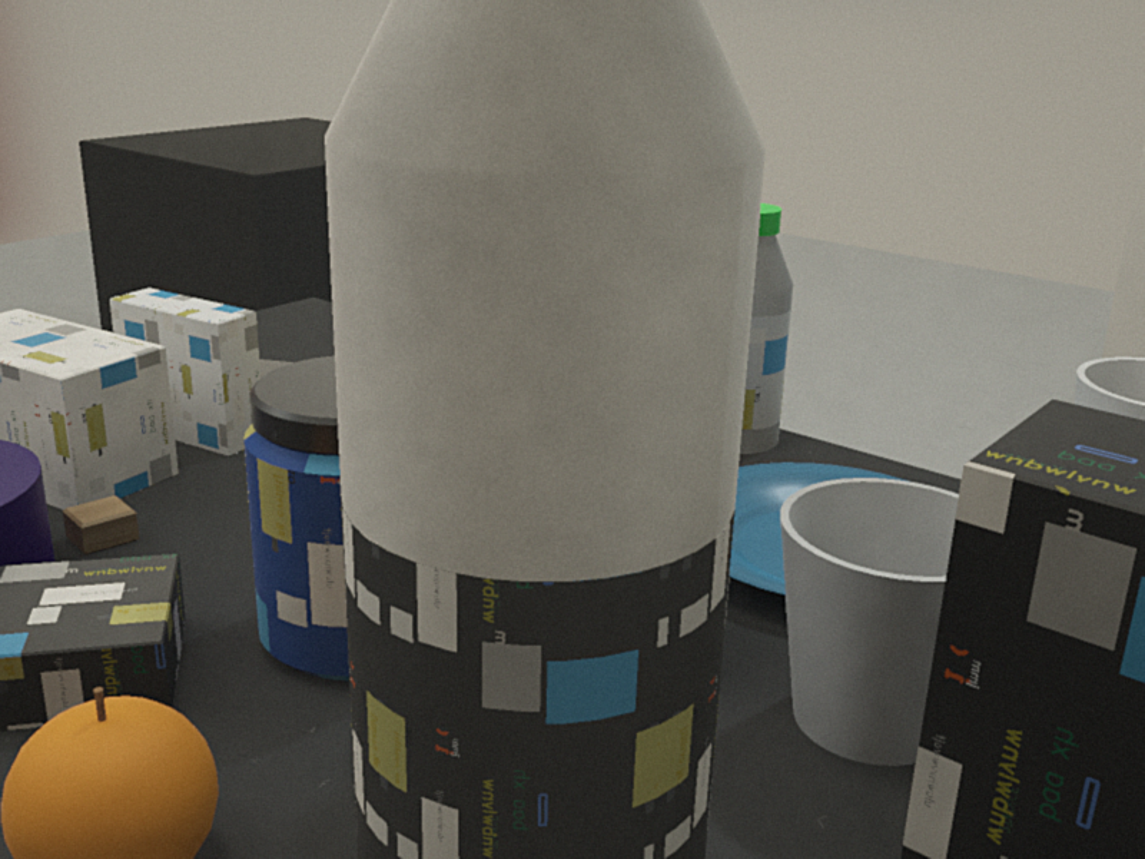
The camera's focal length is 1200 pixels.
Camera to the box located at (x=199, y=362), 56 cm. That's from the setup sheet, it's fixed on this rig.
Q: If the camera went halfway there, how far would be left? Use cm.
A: 28 cm.
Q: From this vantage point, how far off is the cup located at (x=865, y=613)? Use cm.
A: 34 cm.
